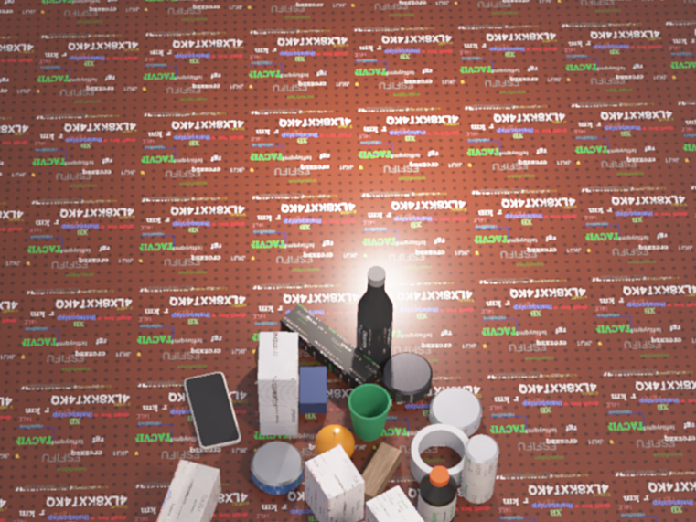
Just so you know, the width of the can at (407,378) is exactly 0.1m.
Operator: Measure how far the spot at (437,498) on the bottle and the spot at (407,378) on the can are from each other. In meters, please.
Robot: 0.33m
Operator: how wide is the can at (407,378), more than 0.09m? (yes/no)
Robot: yes
